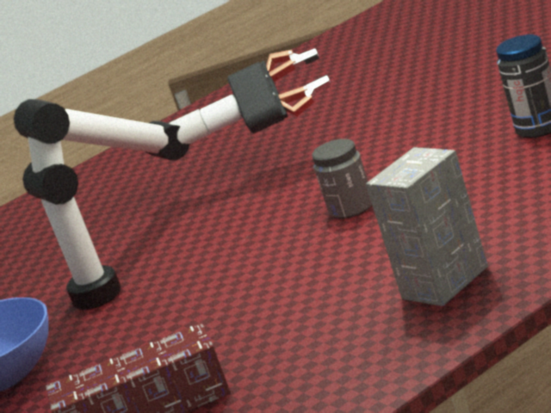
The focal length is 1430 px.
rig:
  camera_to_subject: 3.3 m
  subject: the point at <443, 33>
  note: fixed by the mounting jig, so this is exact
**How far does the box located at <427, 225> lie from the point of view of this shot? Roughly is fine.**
2.1 m

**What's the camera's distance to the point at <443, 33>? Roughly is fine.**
3.3 m

